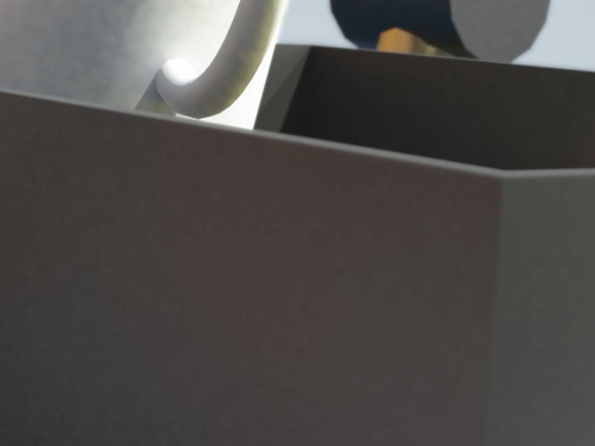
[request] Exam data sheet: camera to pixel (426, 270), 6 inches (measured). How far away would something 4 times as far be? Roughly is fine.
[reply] 24 inches.
